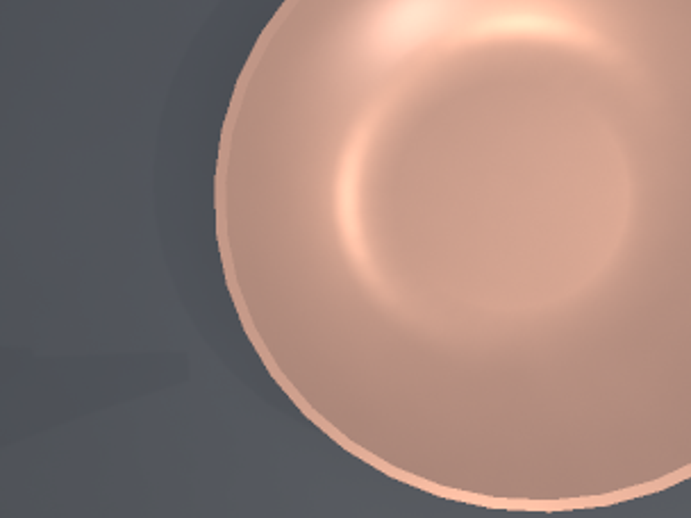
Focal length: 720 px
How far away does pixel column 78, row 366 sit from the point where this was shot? 235 millimetres
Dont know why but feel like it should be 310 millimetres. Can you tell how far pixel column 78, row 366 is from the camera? 235 millimetres
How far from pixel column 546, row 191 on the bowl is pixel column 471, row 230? 23 millimetres
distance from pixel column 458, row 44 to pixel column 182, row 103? 85 millimetres
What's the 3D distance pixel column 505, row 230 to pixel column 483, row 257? 10 millimetres
